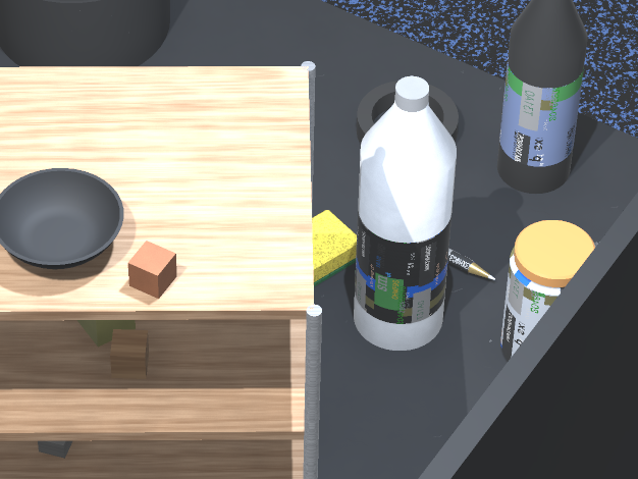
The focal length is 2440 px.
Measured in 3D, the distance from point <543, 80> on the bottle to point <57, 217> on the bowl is 69 centimeters.
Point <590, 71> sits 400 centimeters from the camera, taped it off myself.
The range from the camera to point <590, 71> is 400 centimeters.
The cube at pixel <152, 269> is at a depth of 180 centimeters.
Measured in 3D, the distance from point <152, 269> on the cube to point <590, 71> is 229 centimeters.
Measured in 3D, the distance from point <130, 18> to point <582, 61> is 49 centimeters.
